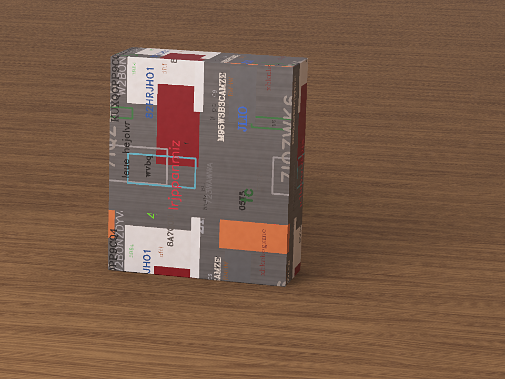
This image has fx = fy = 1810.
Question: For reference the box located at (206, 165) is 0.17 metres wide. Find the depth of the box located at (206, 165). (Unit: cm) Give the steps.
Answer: Actual size = 17.0 cm (from the question)
Endpoints: (109, 163), (303, 170)
Size in the image = √((303 − 109)² + (170 − 163)²) = 194 px
Depth = focal length × actual size / size in the image = 1810 × 17.0 / 194 = 158.6 cm
